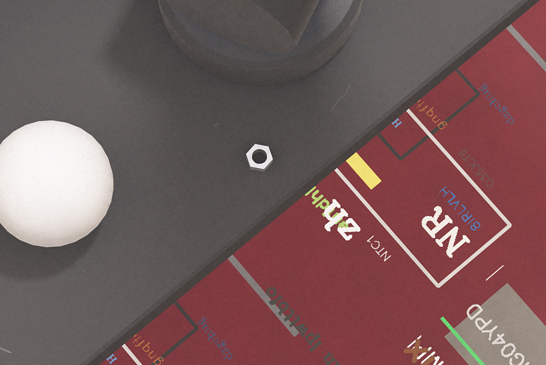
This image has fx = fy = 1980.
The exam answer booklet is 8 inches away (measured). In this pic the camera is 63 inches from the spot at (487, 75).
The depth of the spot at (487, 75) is 63 inches.
